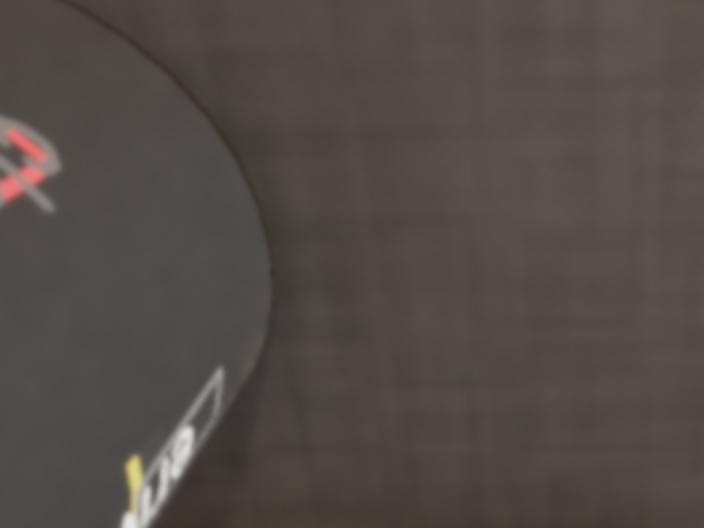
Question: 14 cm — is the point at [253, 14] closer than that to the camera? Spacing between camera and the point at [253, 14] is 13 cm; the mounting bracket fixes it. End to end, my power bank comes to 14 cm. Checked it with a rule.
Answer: yep

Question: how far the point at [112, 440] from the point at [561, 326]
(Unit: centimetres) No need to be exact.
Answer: Straight line: 8 cm.

